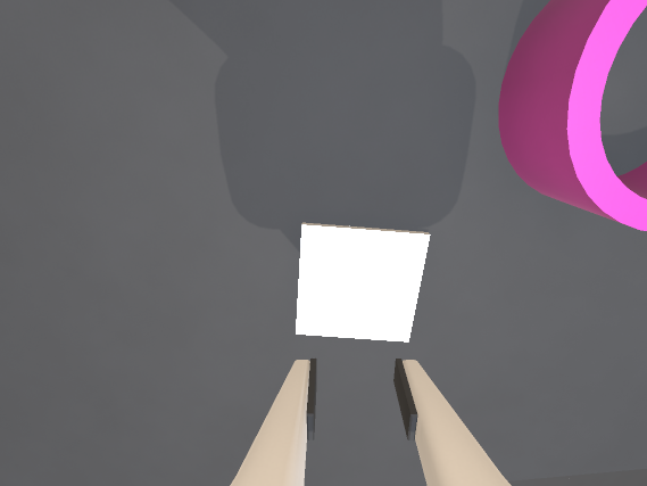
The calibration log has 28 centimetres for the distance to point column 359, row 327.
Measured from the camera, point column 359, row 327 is 28 centimetres away.
